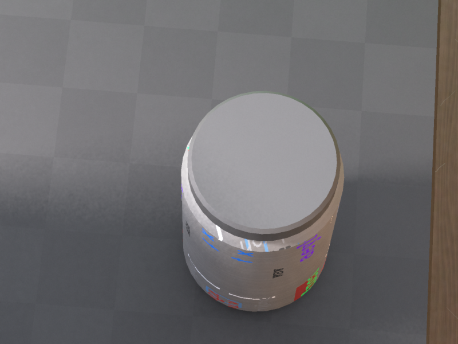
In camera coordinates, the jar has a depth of 80 cm.
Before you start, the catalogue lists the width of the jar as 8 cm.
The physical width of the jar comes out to 8 cm.
